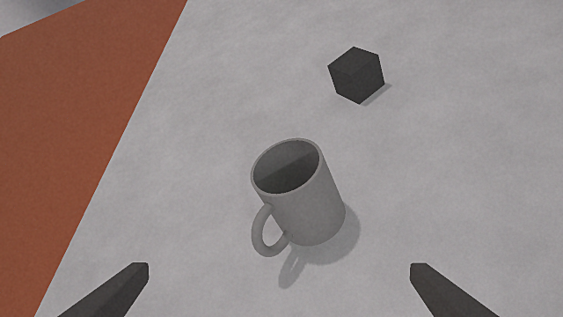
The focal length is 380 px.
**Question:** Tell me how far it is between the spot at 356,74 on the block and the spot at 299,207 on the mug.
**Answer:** 21.2 cm

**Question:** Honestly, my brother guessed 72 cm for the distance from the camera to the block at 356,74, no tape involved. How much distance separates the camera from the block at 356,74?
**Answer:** 46.7 cm

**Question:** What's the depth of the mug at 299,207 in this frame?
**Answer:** 33.2 cm

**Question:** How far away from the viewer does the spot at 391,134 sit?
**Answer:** 43.7 cm

